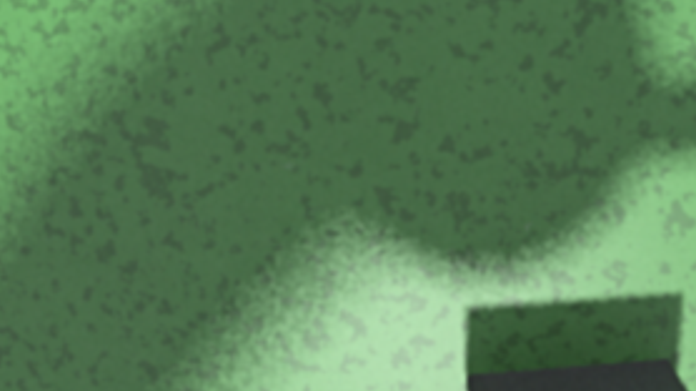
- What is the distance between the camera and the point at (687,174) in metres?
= 0.186
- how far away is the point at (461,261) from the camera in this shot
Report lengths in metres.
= 0.198
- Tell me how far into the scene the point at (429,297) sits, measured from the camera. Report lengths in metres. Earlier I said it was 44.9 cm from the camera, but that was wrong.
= 0.202
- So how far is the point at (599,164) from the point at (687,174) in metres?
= 0.025
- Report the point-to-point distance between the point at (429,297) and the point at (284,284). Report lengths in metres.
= 0.04
